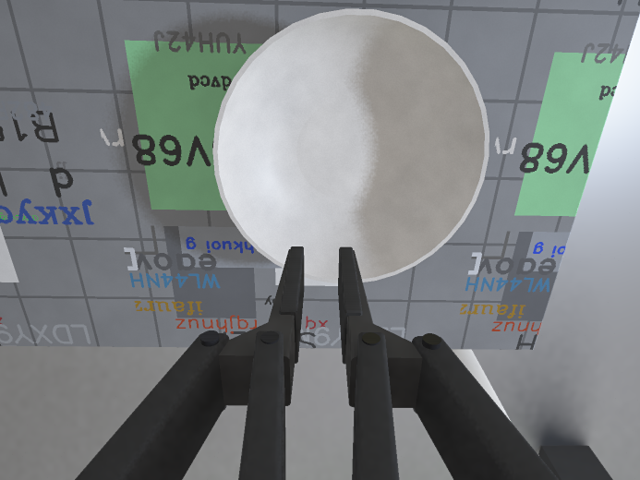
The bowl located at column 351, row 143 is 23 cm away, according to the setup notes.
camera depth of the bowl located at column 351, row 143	23 cm
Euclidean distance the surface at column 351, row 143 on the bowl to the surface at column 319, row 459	147.5 cm
